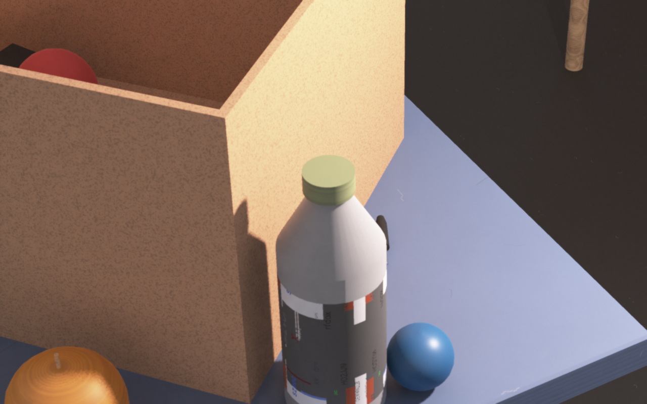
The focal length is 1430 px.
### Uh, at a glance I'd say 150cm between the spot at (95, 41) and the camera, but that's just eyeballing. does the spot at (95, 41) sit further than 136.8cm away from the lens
no

